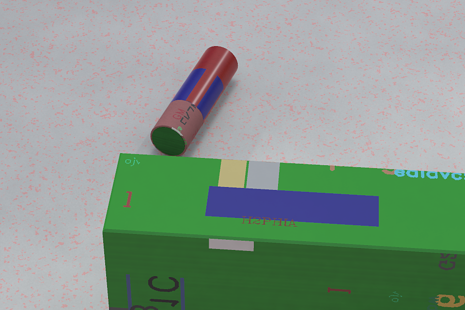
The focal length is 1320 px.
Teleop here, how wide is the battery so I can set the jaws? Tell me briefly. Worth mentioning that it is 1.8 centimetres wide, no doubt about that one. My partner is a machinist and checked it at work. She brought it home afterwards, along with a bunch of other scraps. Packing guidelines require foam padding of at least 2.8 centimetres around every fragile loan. 1.8 centimetres
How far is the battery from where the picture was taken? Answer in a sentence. That's 62.3 centimetres.
